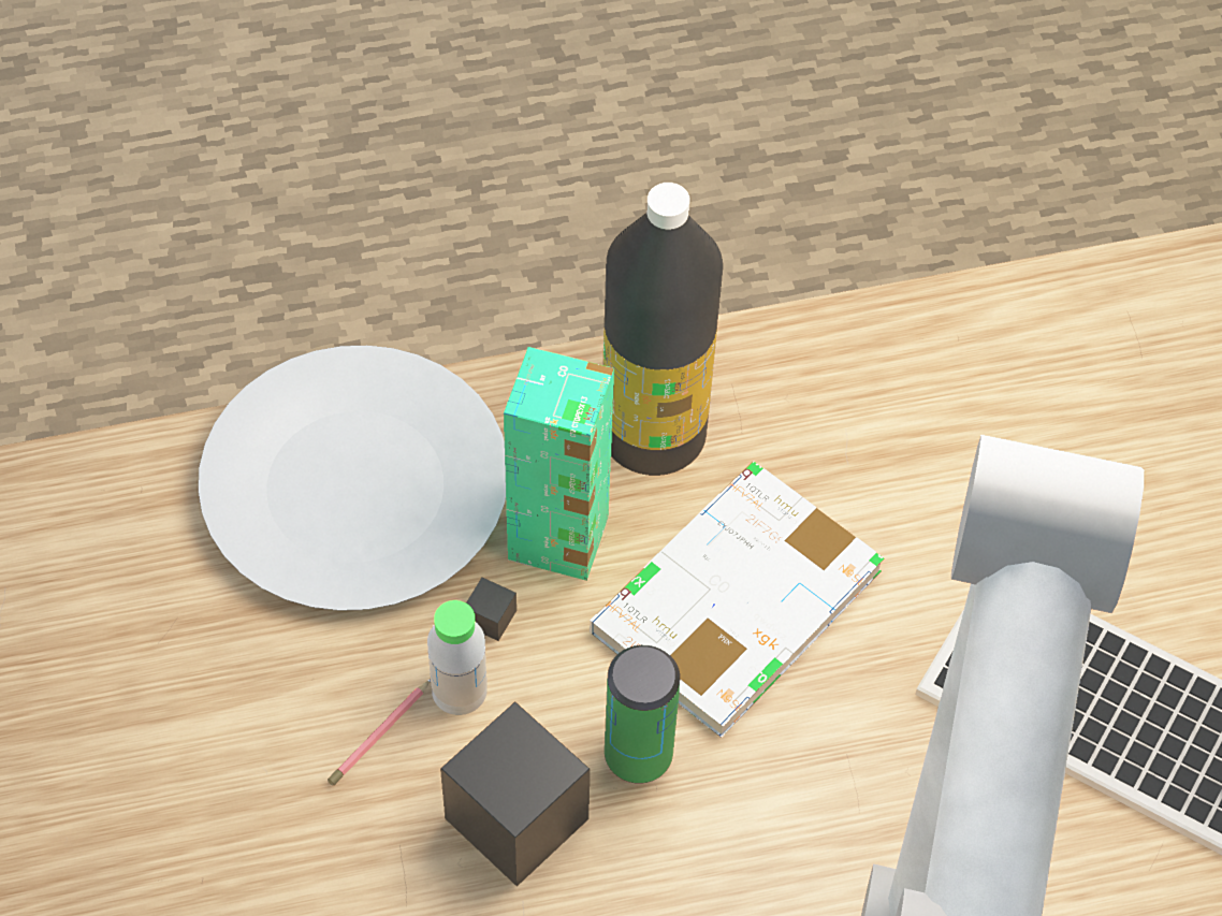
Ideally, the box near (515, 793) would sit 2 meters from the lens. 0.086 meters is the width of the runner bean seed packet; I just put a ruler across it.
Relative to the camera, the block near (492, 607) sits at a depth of 1.9 meters.
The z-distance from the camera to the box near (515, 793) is 1.8 meters.
